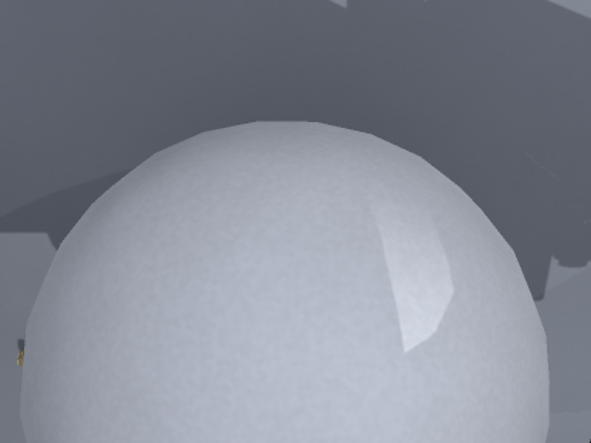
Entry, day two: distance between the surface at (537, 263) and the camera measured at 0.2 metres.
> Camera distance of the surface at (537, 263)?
0.2 metres
